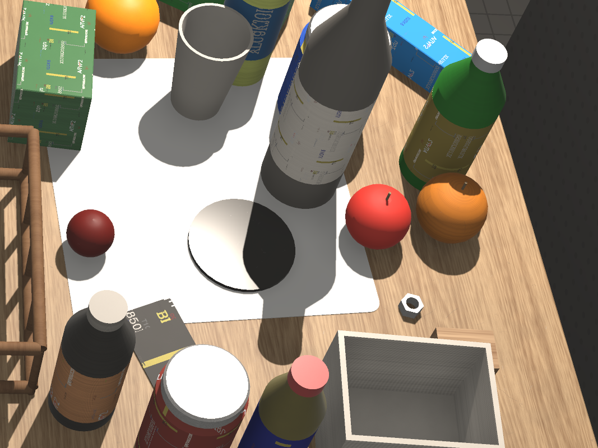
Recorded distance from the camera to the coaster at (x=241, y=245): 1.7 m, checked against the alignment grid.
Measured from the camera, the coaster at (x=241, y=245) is 1.7 m away.
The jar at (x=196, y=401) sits 1.4 m from the camera.
